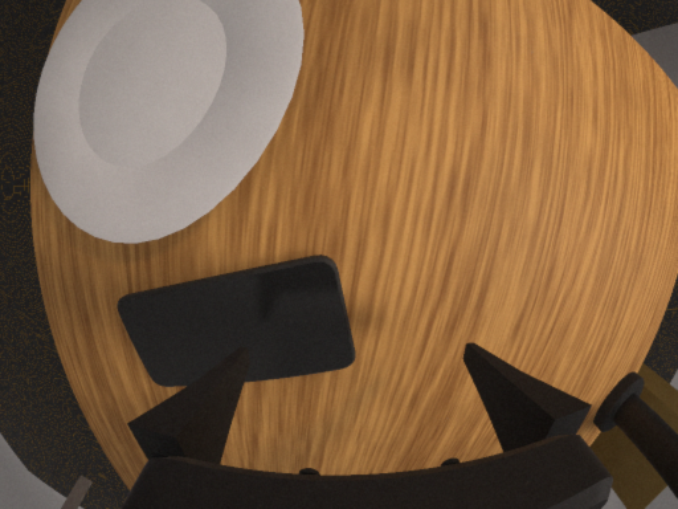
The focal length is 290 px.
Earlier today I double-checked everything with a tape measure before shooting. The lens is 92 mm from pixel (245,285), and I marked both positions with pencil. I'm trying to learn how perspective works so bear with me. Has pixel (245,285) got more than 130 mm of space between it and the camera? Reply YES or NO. NO
